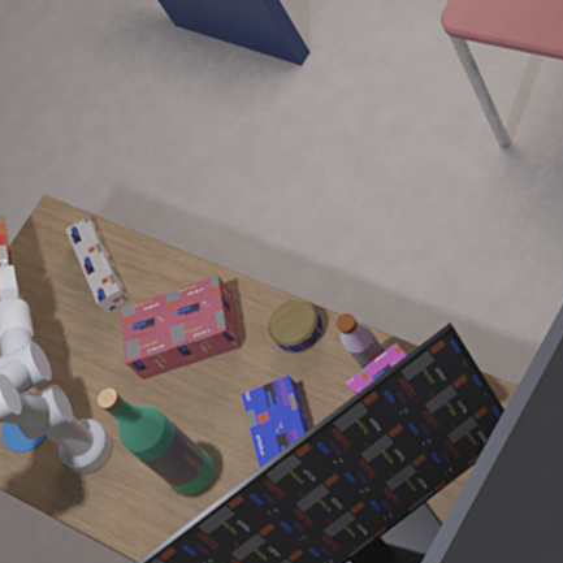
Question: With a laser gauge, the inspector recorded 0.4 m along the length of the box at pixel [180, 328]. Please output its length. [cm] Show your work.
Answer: Real size ≈ 40.0 cm, as given
No estimate is needed, so the answer is 40.0 cm.
